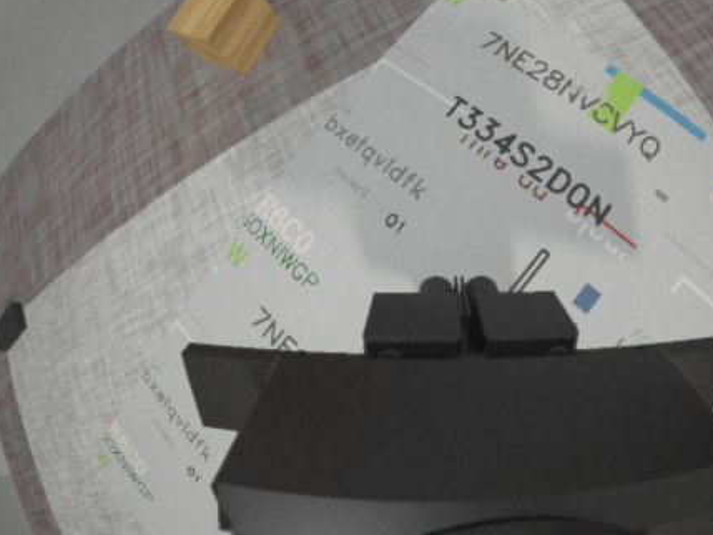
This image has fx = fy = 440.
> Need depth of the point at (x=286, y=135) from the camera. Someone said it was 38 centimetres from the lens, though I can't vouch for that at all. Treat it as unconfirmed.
Measured from the camera, the point at (x=286, y=135) is 17.6 centimetres away.
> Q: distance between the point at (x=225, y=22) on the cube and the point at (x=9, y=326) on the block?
From the point at (x=225, y=22) on the cube to the point at (x=9, y=326) on the block it is 23 centimetres.
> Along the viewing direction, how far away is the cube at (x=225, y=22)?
The camera is separated from the cube at (x=225, y=22) by 16.1 centimetres.
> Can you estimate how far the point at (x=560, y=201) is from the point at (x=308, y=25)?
Measured in 3D, the distance from the point at (x=308, y=25) to the point at (x=560, y=201) is 13.5 centimetres.
